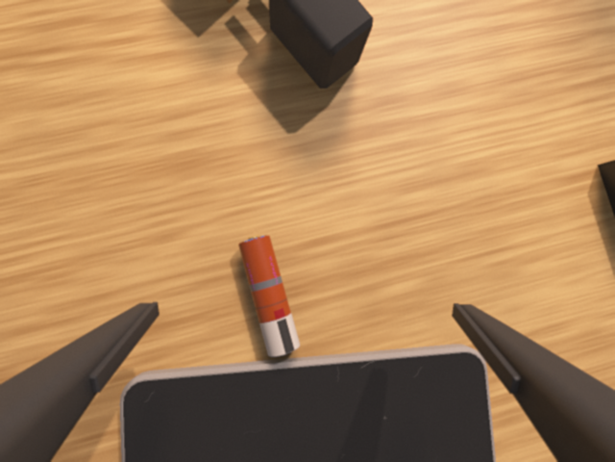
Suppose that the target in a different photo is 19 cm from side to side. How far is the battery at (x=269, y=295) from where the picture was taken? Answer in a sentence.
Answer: The camera is 14 cm from the battery at (x=269, y=295).
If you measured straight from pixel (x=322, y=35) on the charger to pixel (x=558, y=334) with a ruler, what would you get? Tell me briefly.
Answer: Somewhere around 17 cm.
